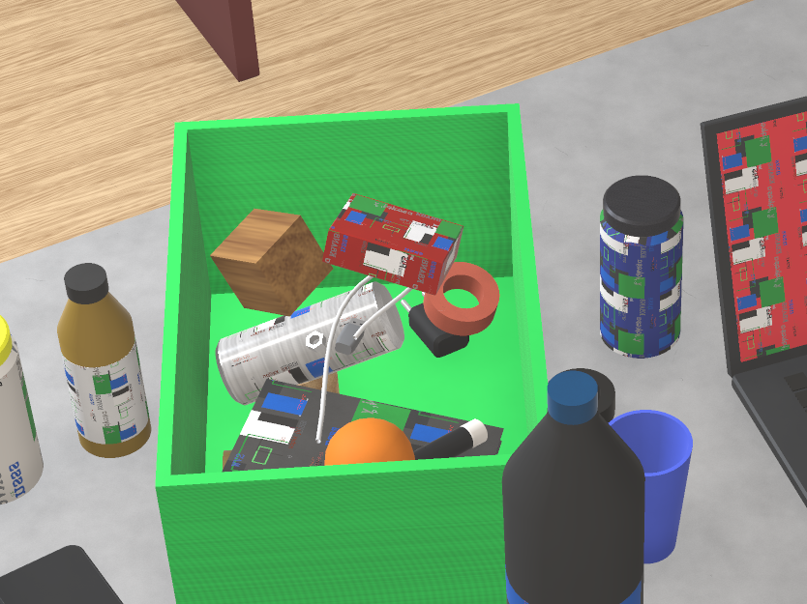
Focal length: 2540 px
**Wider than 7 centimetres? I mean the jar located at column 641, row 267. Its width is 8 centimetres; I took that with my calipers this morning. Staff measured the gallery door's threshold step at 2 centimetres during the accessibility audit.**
yep

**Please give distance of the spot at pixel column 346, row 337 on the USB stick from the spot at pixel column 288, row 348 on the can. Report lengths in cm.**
8 centimetres

